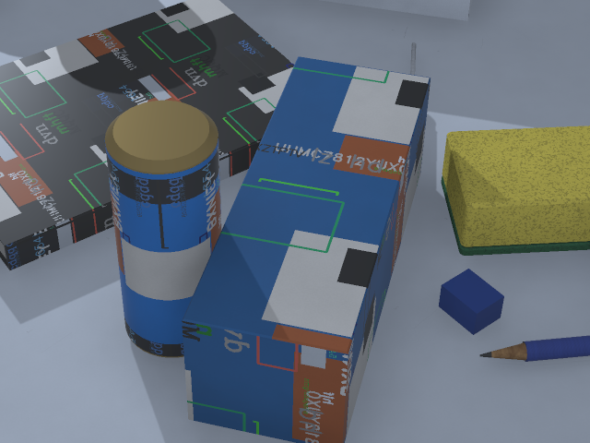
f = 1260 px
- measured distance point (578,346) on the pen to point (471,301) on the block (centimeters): 6
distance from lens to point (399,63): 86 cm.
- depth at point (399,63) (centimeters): 86
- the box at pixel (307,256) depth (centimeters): 61.3
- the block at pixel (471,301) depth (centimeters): 67.2
